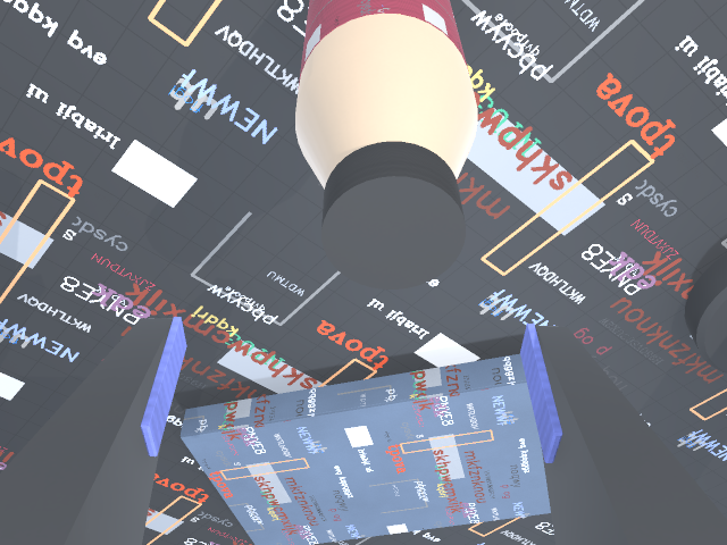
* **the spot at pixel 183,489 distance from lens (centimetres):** 48.1
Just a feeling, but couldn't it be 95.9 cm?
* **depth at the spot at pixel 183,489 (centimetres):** 48.1
